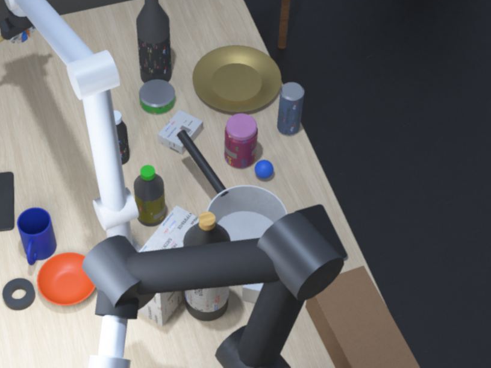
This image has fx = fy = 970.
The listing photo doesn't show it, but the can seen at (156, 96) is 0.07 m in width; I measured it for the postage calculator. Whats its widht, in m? 0.07
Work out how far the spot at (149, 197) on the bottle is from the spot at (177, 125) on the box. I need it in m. 0.23
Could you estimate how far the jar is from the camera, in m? 1.77
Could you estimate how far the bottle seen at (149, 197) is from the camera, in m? 1.68
